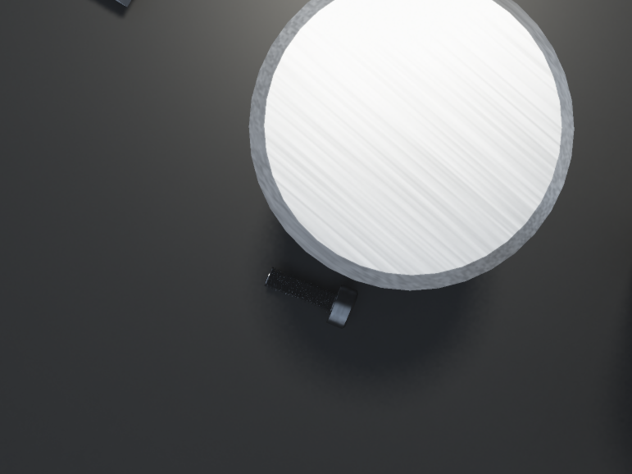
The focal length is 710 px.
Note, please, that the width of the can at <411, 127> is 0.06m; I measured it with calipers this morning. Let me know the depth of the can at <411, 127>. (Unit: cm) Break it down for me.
True span: about 6.0 cm (as stated)
Opposite edges: (297, 242), (526, 13)
Apparent span = sqrt((526 - 297)^2 + (242 - 13)^2) = 324 px
Depth = focal length * true span / apparent span = 710 * 6.0 / 324 = 13.1 cm
